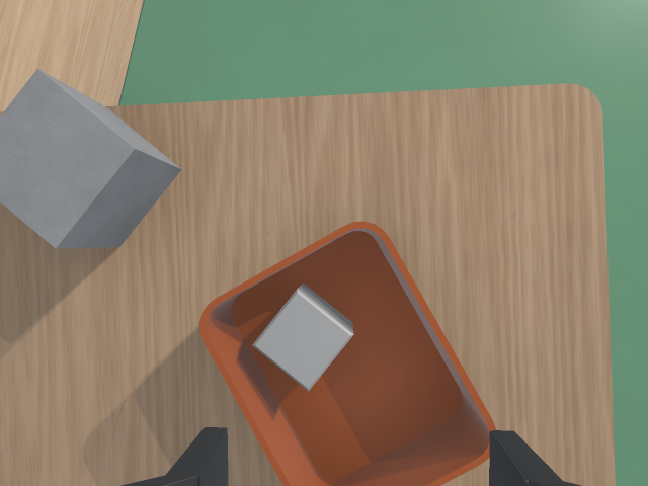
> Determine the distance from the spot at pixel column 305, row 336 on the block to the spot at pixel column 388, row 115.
It comes to 12.9 cm.
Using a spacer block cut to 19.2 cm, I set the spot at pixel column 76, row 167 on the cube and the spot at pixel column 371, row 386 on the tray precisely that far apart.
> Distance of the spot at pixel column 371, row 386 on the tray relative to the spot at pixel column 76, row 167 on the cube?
Using the given value, 19.2 cm.
